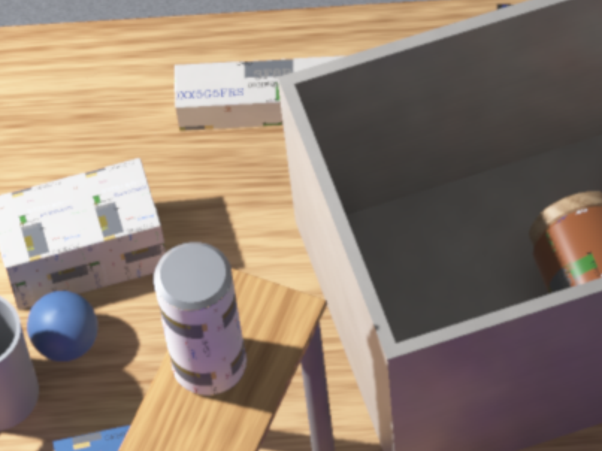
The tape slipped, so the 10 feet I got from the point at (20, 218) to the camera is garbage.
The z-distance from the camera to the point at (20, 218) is 8.4 feet.
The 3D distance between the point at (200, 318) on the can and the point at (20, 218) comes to 1.4 feet.
